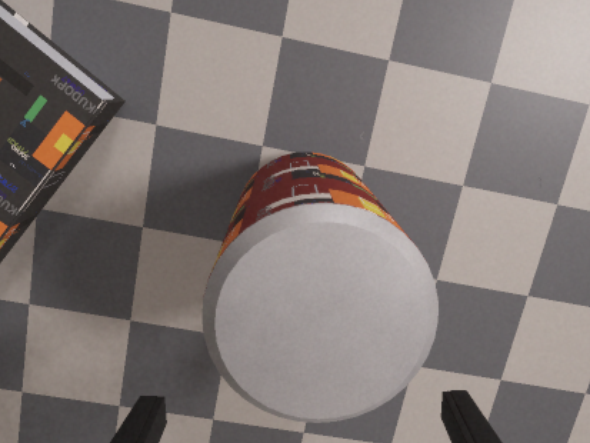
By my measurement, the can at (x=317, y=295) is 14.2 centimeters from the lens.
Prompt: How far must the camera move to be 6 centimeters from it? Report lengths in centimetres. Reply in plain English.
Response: That would be 8.2 centimeters.

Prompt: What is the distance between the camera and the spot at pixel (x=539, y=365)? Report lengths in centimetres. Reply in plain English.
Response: Relative to the camera, the spot at pixel (x=539, y=365) sits at a depth of 28.5 centimeters.

